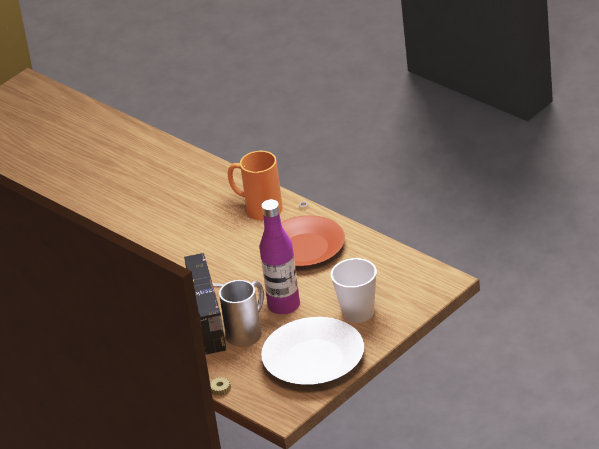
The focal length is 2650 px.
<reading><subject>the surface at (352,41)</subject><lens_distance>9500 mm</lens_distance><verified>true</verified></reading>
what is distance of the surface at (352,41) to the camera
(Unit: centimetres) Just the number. 950
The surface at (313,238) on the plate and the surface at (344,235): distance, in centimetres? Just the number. 9
